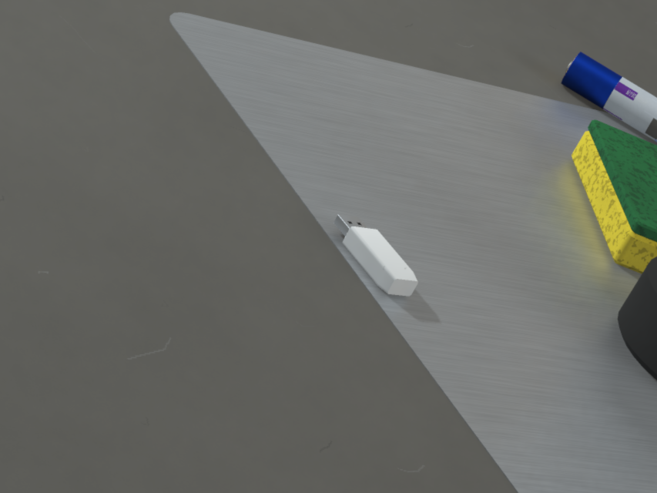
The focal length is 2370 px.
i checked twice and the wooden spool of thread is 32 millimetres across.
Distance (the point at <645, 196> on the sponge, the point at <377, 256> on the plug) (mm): 217
